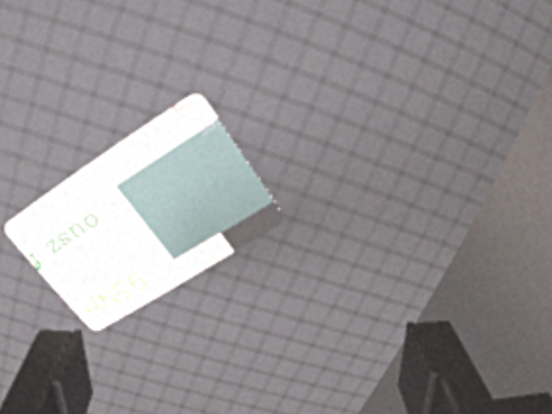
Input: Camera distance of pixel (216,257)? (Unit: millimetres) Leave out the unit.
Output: 205
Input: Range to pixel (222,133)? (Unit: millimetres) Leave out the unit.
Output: 187
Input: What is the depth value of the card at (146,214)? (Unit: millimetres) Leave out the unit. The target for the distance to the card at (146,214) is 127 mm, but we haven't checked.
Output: 196
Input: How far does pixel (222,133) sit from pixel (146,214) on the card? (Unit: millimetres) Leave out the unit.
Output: 39
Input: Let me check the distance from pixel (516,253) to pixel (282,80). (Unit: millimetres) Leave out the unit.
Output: 115
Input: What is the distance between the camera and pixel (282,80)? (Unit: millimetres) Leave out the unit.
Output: 182
